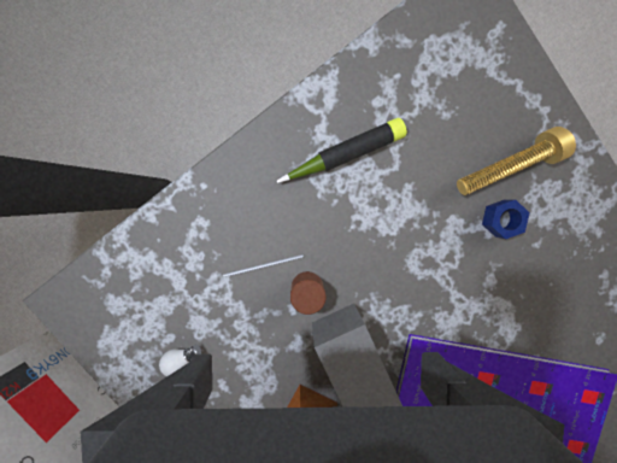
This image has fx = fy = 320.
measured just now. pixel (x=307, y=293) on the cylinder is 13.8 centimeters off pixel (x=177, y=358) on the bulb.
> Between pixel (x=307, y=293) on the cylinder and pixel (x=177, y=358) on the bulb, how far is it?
13.8 centimeters
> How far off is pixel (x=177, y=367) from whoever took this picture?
29.2 centimeters
